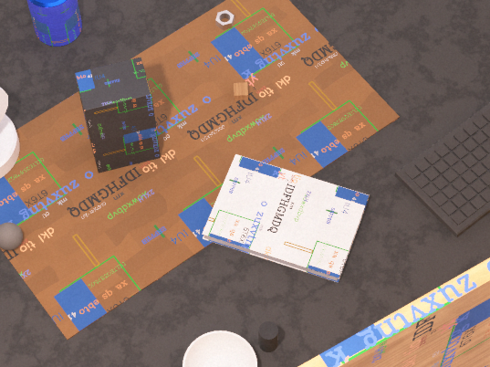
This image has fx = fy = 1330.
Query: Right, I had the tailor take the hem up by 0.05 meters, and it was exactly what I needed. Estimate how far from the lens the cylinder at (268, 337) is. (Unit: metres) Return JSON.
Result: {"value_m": 1.77}
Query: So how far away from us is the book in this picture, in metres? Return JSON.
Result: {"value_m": 1.88}
